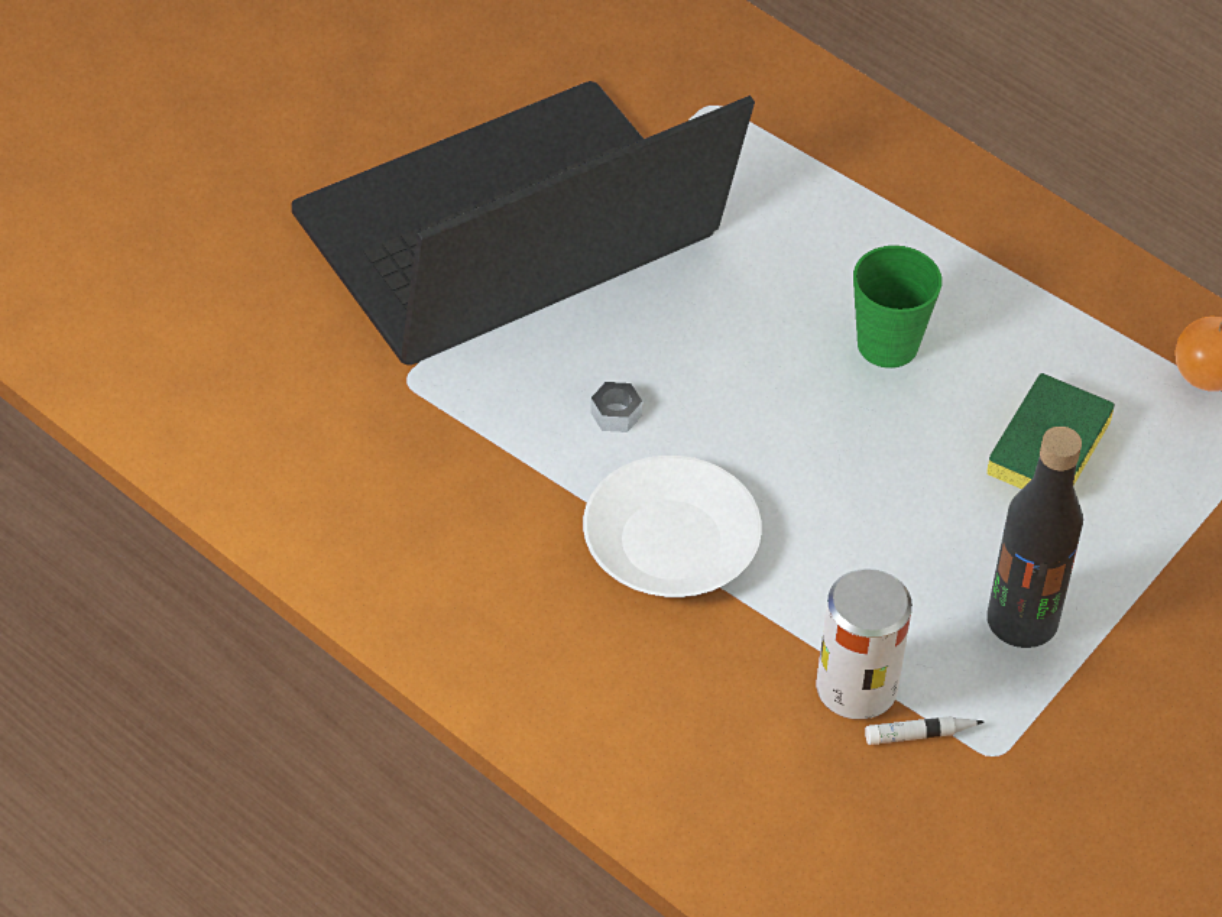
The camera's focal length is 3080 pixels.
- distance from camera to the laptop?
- Roughly 2.57 m from the viewpoint.
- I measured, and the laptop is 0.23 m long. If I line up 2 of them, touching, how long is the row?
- That would be 0.46 m.
